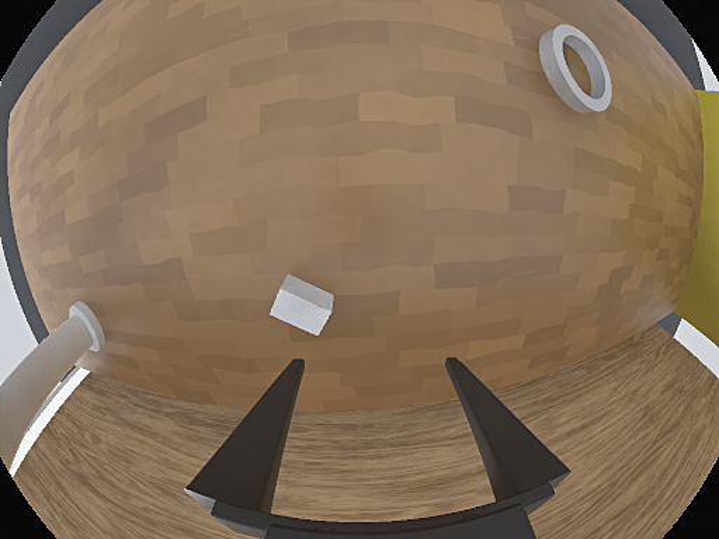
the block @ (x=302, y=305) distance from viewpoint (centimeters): 20
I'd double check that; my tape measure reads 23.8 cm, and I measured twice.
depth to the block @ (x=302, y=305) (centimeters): 23.8
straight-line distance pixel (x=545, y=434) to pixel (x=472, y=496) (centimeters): 20
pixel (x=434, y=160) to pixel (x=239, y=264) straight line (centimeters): 23.4
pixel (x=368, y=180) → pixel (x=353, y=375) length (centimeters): 24.8
